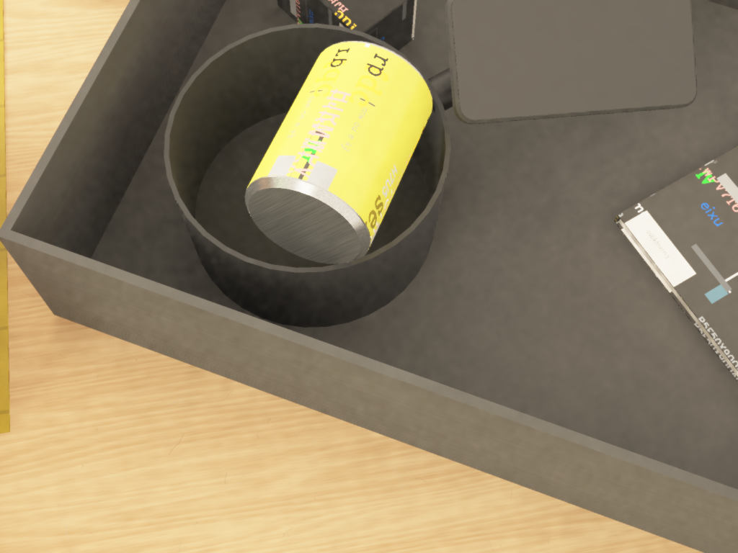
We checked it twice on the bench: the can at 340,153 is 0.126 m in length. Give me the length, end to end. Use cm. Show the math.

True span ≈ 12.6 cm (as stated)
Answer: 12.6 cm
